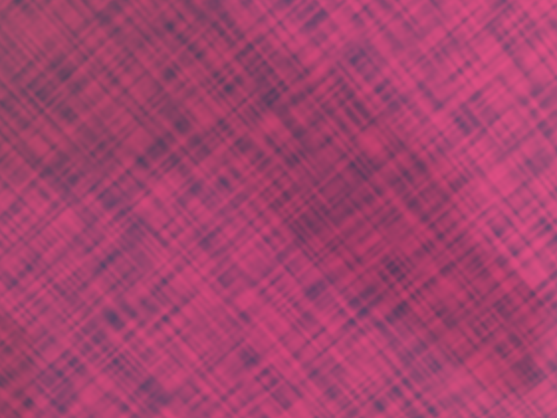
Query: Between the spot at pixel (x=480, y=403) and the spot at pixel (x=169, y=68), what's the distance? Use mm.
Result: 103 millimetres
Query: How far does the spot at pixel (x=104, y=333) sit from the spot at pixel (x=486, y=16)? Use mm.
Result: 111 millimetres
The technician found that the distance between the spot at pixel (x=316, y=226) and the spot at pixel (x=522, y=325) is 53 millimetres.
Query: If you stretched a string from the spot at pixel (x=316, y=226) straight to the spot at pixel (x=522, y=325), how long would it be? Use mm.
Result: 53 millimetres
